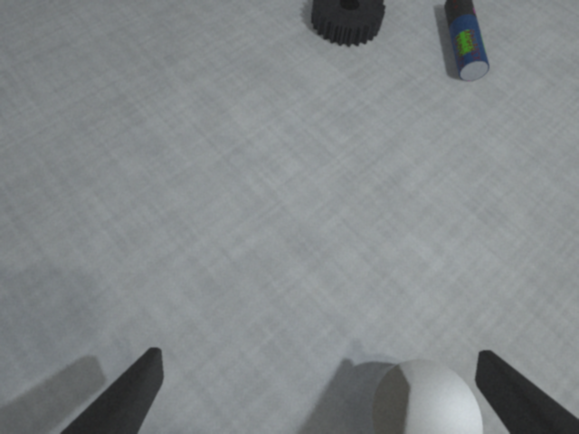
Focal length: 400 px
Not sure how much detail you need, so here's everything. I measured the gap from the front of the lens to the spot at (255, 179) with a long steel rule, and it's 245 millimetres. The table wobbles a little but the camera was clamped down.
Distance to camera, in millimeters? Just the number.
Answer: 245
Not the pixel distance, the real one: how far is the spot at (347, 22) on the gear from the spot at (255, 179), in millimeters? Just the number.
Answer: 138
